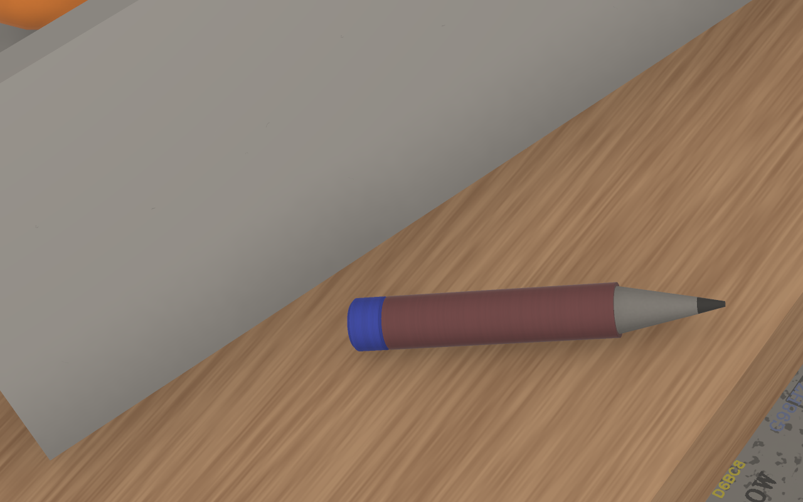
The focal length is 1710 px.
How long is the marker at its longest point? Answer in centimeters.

10.5

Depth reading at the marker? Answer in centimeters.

47

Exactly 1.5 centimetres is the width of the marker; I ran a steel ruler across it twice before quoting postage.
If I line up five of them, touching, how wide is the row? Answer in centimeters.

7.5

